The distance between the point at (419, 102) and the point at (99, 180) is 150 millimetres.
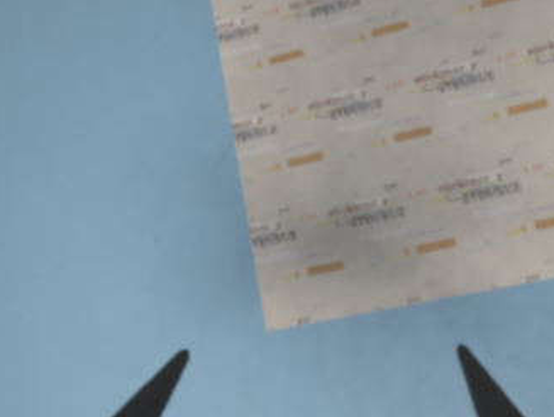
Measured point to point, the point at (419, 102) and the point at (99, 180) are 150 millimetres apart.
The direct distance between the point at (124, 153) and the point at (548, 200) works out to 186 millimetres.
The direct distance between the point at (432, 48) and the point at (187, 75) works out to 111 millimetres.
